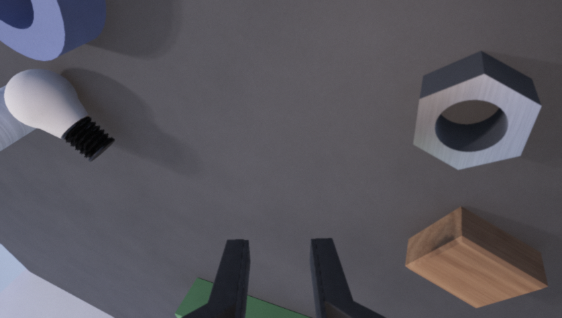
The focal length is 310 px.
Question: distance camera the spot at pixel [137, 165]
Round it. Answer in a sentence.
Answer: The camera is separated from the spot at pixel [137, 165] by 19 centimeters.

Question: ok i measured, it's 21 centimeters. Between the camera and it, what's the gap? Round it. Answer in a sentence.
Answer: Along the camera's viewing axis, the spot at pixel [137, 165] is 21 centimeters out.

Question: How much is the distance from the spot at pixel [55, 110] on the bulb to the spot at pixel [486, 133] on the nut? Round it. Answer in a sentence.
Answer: From the spot at pixel [55, 110] on the bulb to the spot at pixel [486, 133] on the nut it is 19 centimeters.

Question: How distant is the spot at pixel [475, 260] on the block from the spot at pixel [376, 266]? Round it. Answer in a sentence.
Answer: The vector from the spot at pixel [475, 260] on the block to the spot at pixel [376, 266] has a length of 7 centimeters.

